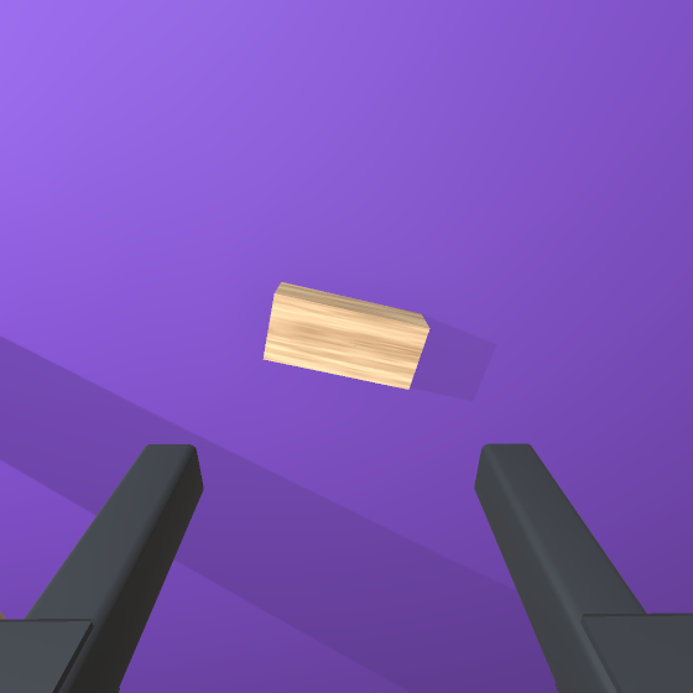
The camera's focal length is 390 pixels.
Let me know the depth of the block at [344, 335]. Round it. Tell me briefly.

8 in.

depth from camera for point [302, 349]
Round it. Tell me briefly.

Depth: 8 in.

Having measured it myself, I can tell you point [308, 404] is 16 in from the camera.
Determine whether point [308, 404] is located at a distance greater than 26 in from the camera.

No.

